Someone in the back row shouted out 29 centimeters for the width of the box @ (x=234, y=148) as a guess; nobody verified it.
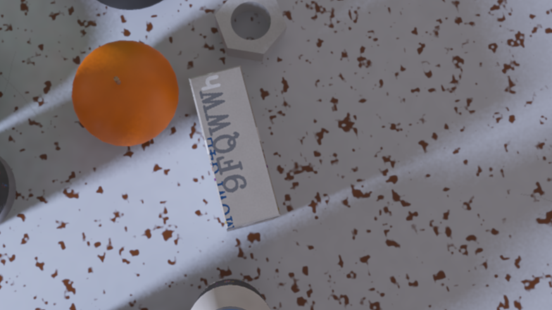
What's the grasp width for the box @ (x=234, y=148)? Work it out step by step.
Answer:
Distance ≈ 39.2 cm
Opposite edges: (208, 154), (260, 141)
Size in pixels = √((260 - 208)² + (154 - 141)²) = 54 px
Focal length ≈ 750 px
Real size = distance · size in pixels / focal length = 39.2 · 54 / 750 = 2.8 cm
